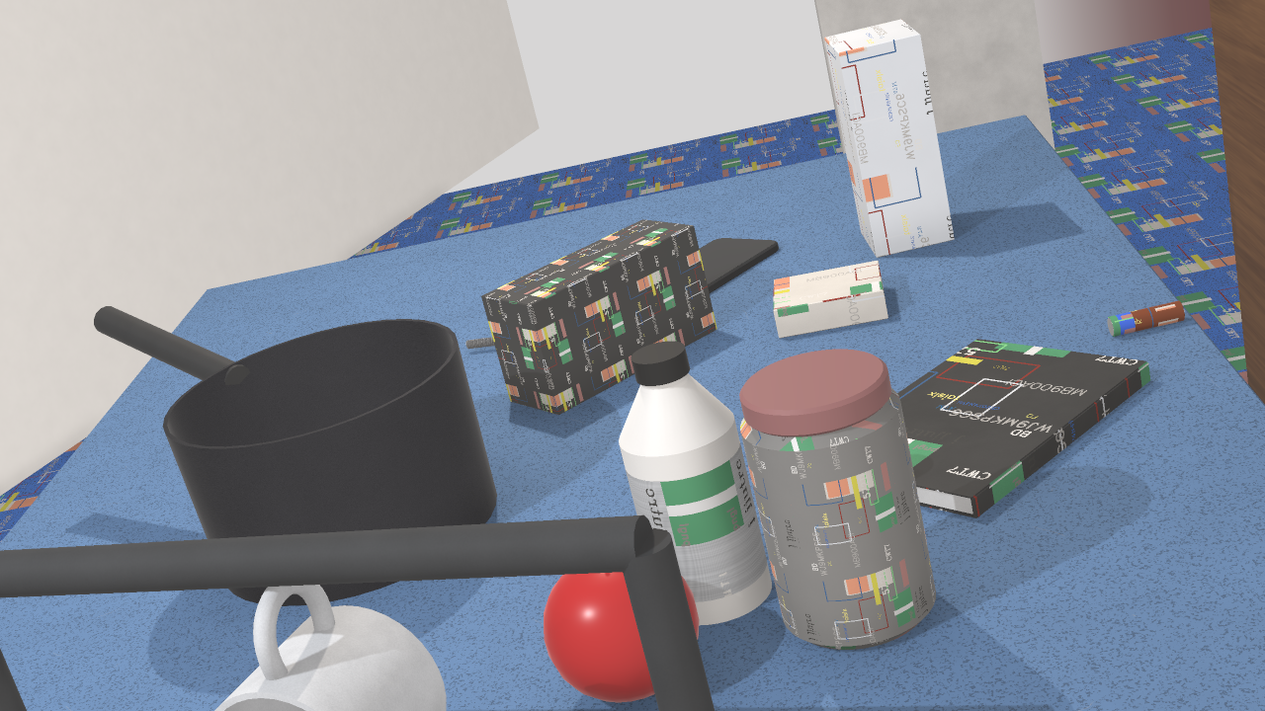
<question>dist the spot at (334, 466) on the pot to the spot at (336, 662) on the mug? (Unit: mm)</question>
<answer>284</answer>
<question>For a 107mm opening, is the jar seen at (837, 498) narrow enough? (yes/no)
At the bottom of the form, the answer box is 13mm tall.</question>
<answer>yes</answer>
